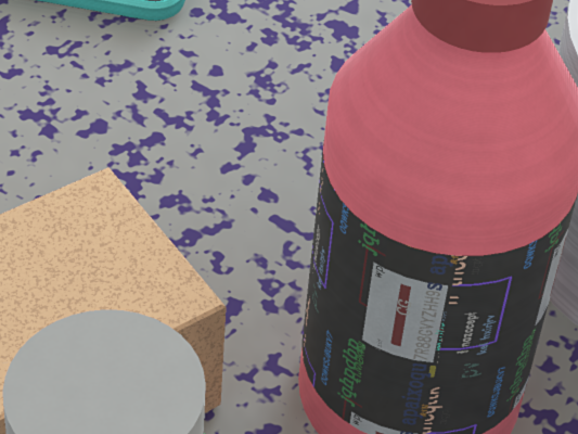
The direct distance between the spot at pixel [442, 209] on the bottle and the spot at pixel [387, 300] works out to 3.5 centimeters.
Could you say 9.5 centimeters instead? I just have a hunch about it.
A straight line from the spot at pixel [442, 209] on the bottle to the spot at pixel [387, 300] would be 3.5 centimeters long.
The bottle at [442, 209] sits 35.3 centimeters from the camera.
